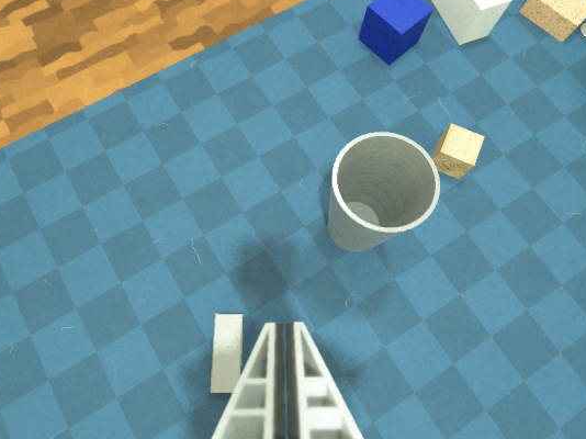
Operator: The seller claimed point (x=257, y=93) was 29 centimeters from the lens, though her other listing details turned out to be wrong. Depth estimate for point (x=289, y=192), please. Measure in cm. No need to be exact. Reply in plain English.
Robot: The depth of point (x=289, y=192) is 39 centimeters.
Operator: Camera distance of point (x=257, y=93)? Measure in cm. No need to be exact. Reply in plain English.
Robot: The depth of point (x=257, y=93) is 42 centimeters.
